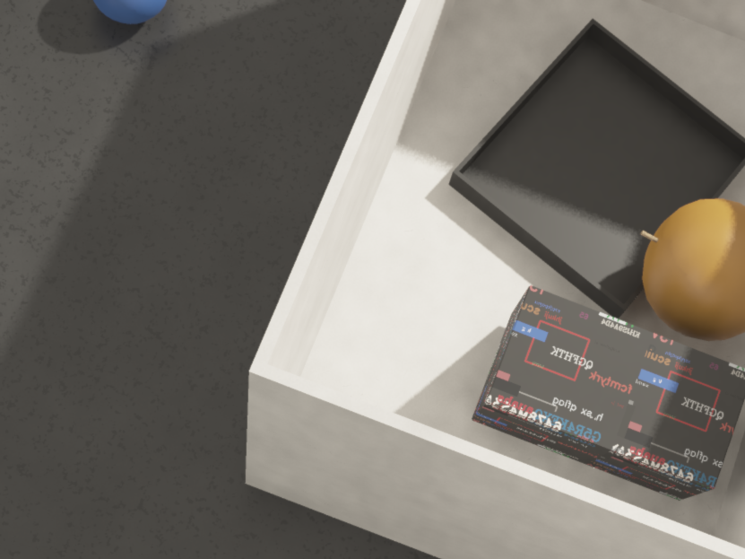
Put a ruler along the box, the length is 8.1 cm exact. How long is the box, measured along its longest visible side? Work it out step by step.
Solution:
Actual size = 8.1 cm (from the question)
There's nothing to calculate: the length is 8.1 cm.
